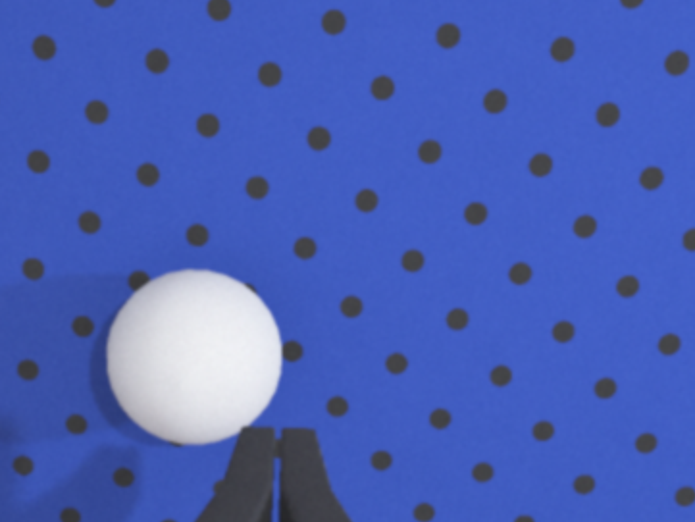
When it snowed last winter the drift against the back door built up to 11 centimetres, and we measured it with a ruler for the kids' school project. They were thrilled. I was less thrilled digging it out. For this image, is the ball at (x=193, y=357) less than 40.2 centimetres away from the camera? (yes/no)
Yes.
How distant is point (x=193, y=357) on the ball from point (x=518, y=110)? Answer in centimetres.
Just about 13.6 centimetres.
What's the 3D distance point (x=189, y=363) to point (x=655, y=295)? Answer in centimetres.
Approximately 16.5 centimetres.
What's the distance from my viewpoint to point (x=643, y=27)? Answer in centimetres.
Estimated at 30 centimetres.
